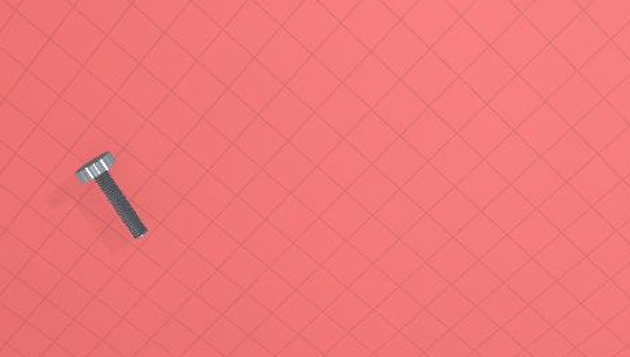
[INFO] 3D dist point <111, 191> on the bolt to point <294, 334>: 7.5 cm
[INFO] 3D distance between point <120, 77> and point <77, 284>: 7 cm
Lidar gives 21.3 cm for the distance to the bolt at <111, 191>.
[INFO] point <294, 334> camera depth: 23.8 cm
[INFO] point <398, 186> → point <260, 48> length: 5.8 cm
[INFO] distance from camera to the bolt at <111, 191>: 21.3 cm
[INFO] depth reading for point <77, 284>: 23.1 cm
